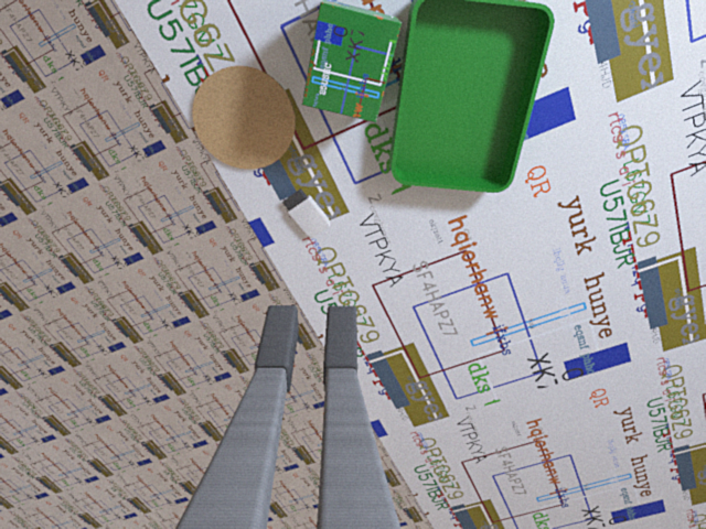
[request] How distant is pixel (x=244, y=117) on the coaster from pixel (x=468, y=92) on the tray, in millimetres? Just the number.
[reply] 203
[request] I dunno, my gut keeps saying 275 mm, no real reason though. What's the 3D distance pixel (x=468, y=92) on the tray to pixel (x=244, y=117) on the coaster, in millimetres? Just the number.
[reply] 203
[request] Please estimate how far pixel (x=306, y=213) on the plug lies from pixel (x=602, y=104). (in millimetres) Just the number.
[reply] 292
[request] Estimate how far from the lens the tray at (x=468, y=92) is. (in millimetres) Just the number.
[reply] 449
